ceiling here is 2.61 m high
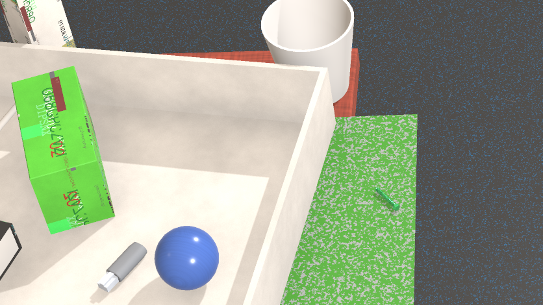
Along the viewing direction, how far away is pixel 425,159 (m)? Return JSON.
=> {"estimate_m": 2.33}
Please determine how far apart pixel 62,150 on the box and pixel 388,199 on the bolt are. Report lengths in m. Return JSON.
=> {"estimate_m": 0.3}
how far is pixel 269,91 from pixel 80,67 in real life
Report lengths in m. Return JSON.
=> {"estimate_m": 0.19}
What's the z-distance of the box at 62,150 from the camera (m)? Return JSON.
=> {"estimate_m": 1.3}
